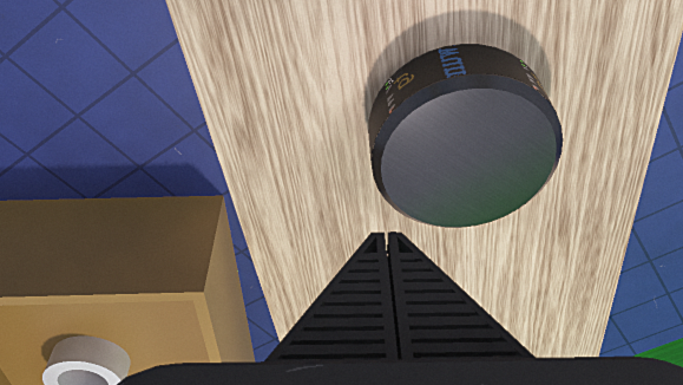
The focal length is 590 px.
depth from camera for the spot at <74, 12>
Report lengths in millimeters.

251

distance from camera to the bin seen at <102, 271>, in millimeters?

278

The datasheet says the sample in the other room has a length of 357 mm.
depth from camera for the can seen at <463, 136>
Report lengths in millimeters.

252

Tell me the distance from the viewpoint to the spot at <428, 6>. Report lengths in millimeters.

251

